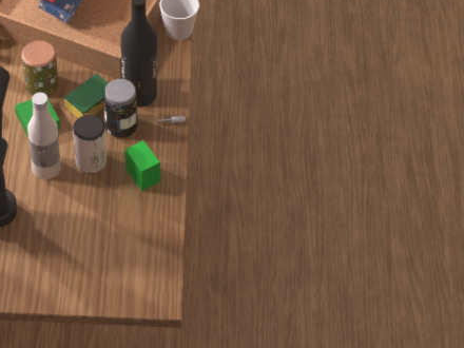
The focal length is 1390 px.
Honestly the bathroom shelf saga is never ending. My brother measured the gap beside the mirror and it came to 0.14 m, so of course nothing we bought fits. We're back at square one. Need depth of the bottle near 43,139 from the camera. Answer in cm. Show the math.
Physical span: about 5.9 cm
Endpoints: (28, 137), (57, 134)
Span in the image = sqrt((57 - 28)^2 + (137 - 134)^2) = 29 px
Distance from the camera = focal length * physical span / span in the image = 1390 * 5.9 / 29 = 282.8 cm
